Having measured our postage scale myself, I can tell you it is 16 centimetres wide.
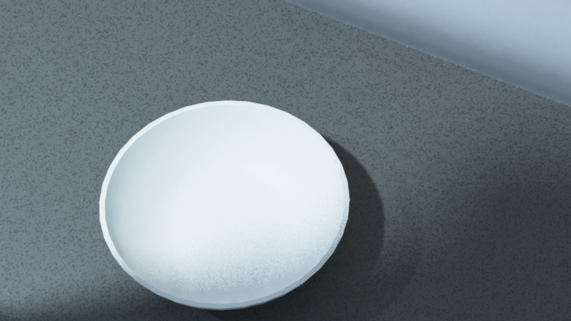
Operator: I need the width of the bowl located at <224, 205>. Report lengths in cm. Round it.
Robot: 14 centimetres
